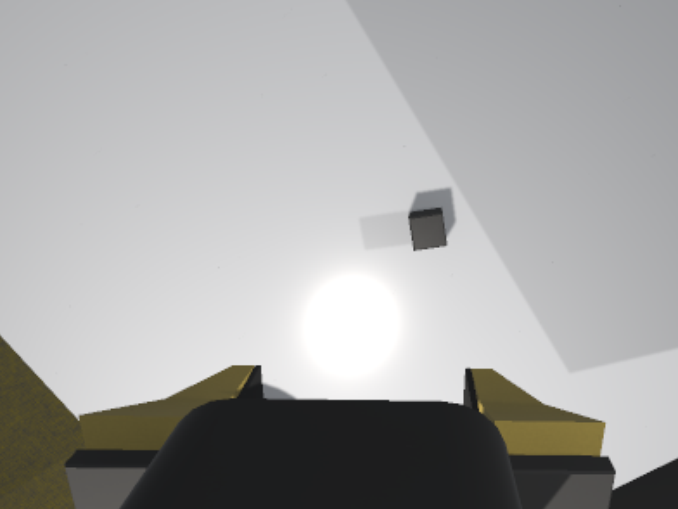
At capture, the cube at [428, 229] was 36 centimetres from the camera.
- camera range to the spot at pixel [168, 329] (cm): 43.1
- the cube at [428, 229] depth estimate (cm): 36
